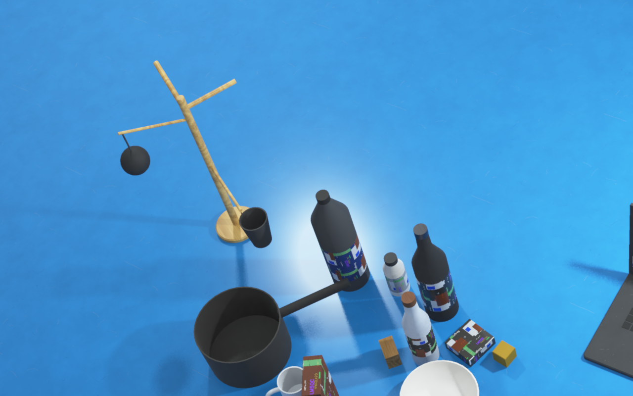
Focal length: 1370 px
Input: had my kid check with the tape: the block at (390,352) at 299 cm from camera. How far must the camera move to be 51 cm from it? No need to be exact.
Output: That would be 248 cm.
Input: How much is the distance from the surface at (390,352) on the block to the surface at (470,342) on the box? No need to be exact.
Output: It comes to 17 cm.
